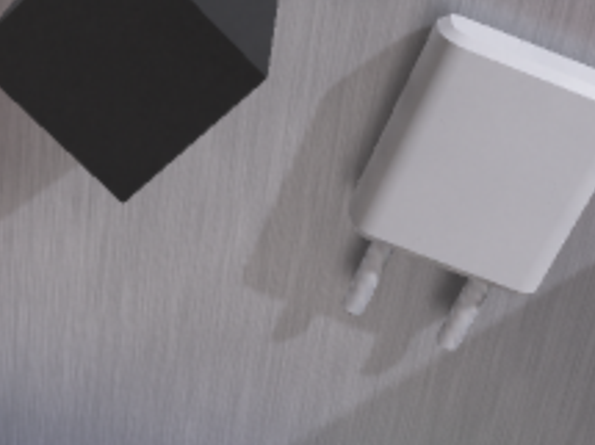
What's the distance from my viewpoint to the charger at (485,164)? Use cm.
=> 20.3 cm.
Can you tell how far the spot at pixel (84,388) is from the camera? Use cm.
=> 24.2 cm.
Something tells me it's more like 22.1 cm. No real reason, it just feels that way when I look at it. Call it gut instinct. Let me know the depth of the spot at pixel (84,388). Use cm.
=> 24.2 cm.
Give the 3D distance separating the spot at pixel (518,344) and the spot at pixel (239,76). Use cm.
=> 9.4 cm.
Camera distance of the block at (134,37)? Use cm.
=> 16.7 cm.
